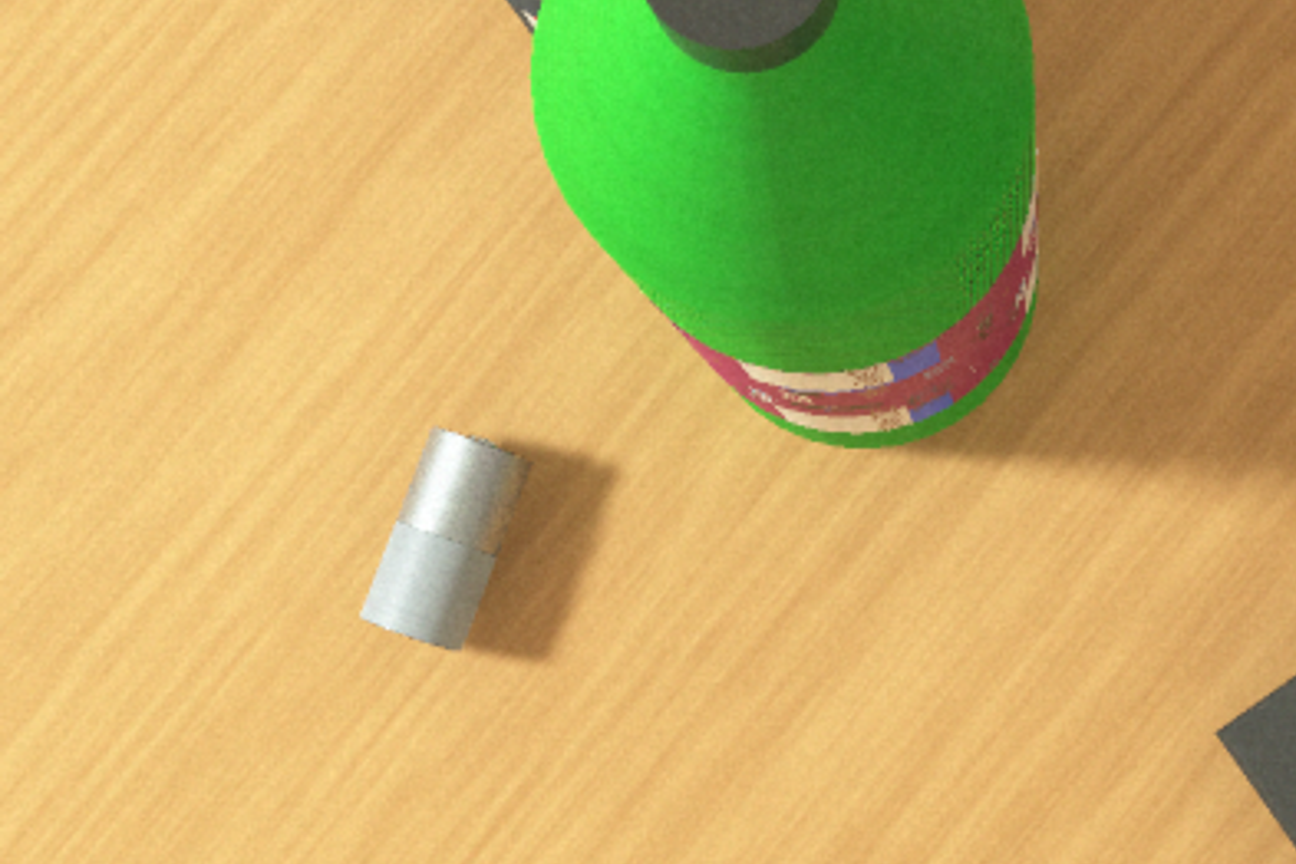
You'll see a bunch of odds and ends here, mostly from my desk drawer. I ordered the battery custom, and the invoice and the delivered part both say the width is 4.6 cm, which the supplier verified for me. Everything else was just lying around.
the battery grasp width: 4.6 cm.
